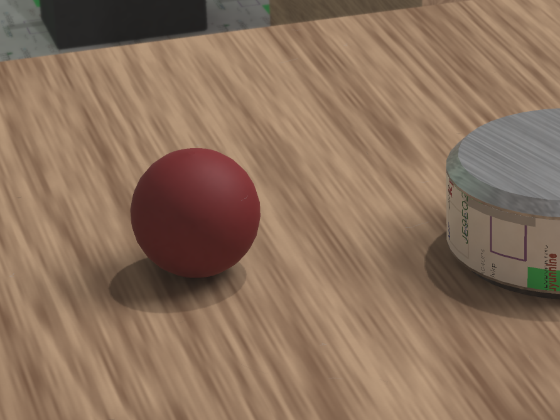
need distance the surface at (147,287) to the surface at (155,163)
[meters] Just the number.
0.041
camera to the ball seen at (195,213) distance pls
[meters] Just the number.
0.723
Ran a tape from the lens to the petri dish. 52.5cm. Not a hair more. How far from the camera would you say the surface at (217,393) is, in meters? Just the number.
0.678
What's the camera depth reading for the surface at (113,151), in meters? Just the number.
0.848
